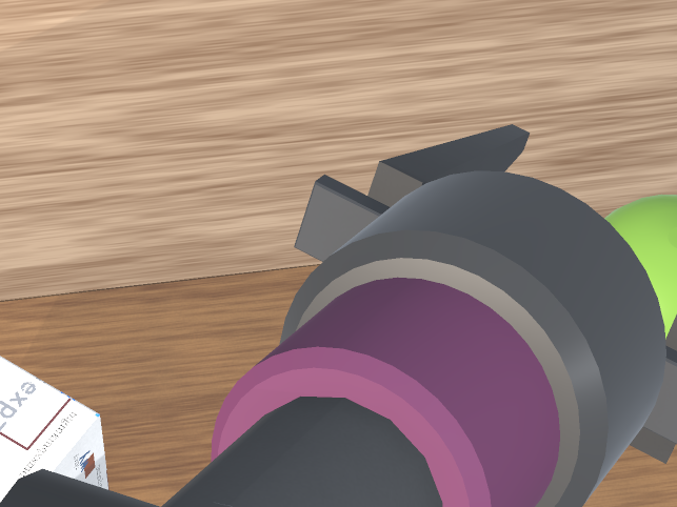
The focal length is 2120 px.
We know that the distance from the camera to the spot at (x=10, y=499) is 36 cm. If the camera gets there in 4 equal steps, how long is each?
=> 9 cm
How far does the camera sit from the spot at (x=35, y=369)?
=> Around 77.4 cm
